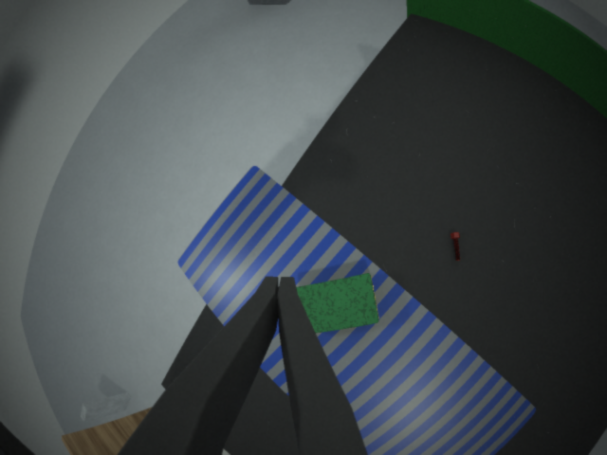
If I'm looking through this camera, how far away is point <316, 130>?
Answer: ~1451 millimeters
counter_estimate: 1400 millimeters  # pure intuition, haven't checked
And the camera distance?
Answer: ~1451 millimeters
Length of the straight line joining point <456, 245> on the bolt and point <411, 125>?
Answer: ~213 millimeters
